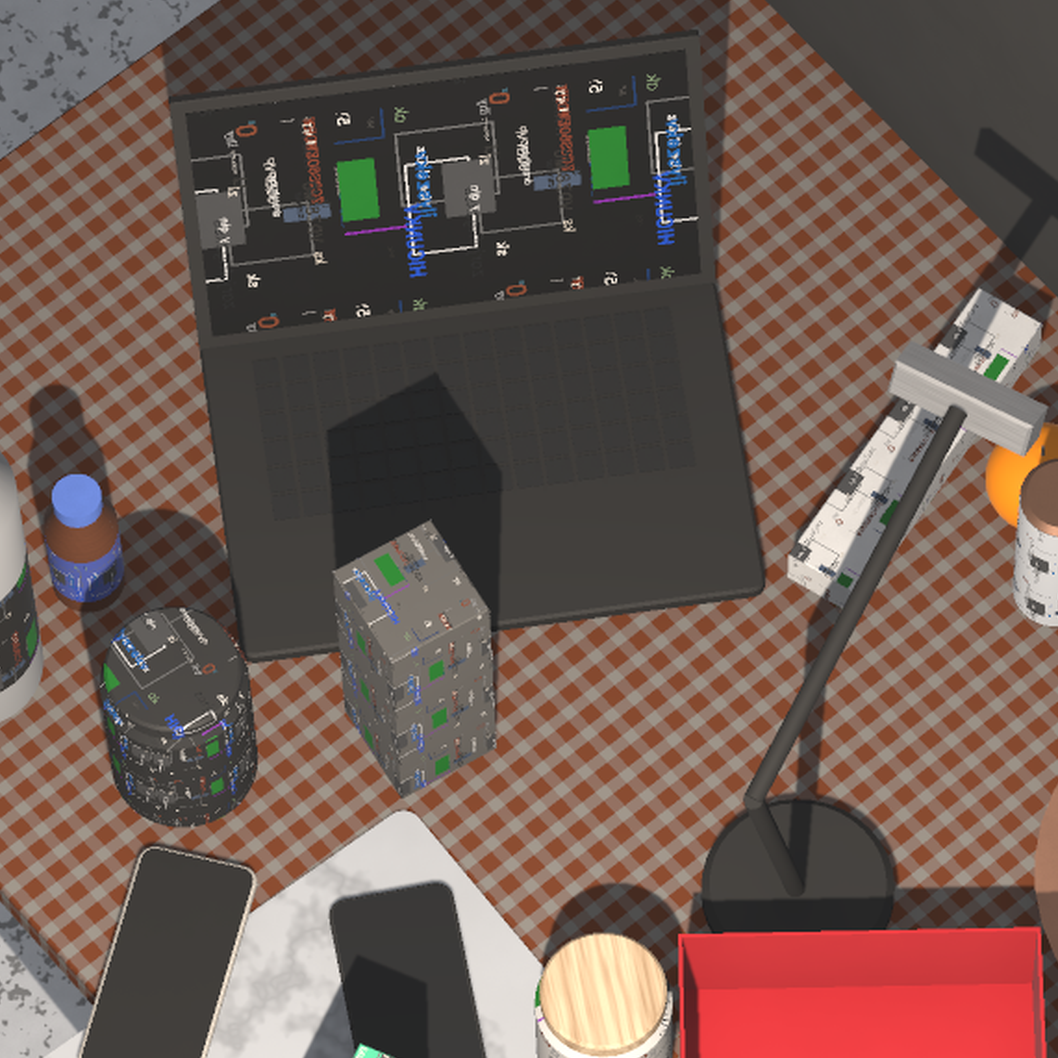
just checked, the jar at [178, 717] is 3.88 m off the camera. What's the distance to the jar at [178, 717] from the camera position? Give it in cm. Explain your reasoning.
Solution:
Distance from the camera ≈ 388.0 cm (your figure)
There's nothing to calculate: the depth is 388.0 cm.
